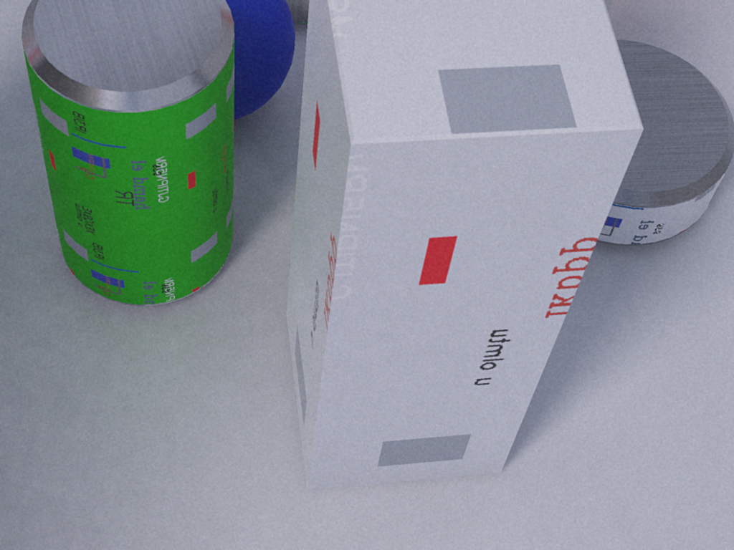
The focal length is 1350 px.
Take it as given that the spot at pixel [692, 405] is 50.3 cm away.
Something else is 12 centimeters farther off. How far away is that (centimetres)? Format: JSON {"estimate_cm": 62.3}
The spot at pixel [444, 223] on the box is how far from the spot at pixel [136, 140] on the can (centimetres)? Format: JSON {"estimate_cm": 12.4}
